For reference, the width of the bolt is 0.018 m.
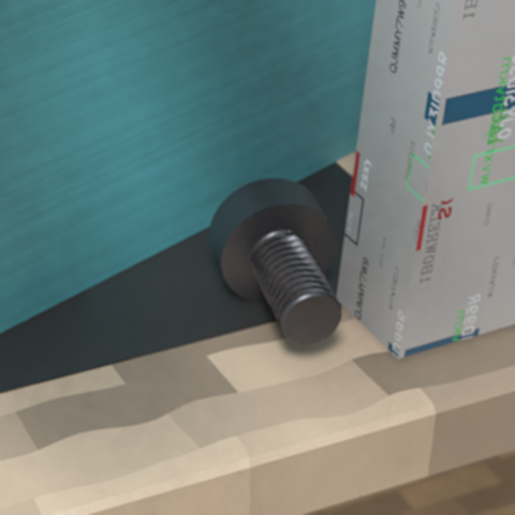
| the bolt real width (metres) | 0.018 |
